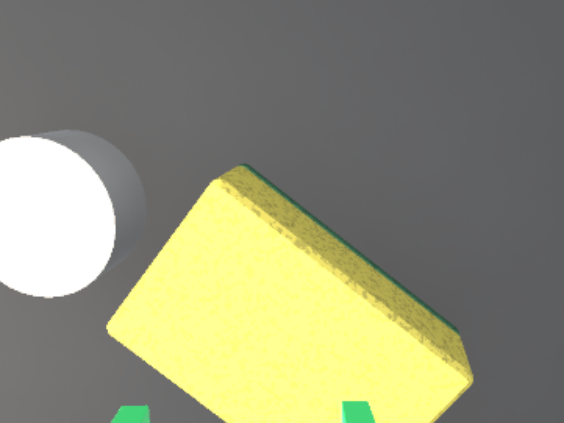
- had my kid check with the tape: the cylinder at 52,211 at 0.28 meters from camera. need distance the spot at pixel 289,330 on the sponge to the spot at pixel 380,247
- It comes to 0.07 meters.
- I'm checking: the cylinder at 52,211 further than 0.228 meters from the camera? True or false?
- true
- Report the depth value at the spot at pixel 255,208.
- The camera is 0.251 meters from the spot at pixel 255,208.
